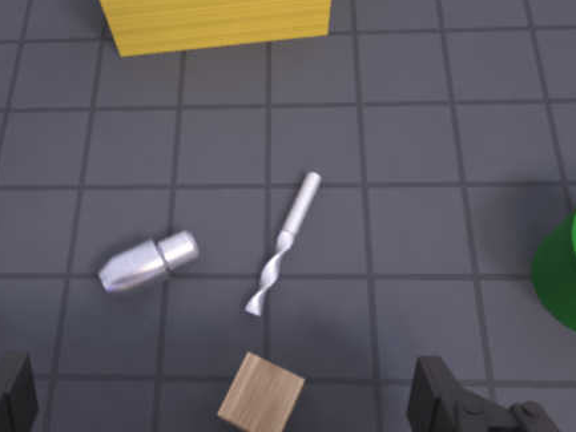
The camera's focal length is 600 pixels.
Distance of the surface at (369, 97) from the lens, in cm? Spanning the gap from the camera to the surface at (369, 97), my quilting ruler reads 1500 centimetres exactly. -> Roughly 26.3 centimetres. The 1500 centimetres figure must have the wrong number or unit.
